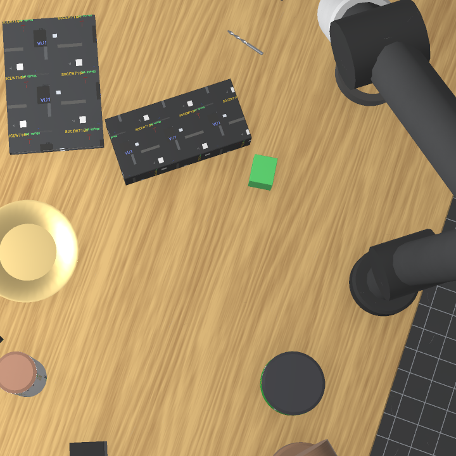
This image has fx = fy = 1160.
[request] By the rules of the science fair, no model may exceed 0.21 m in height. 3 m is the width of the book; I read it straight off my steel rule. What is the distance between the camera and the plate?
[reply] around 1.62 m
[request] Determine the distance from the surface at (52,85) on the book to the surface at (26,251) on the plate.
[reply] around 0.24 m
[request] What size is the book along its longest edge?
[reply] around 0.2 m
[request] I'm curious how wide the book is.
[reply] That 3 m doesn't fit this picture. I'd estimate 0.13 m.
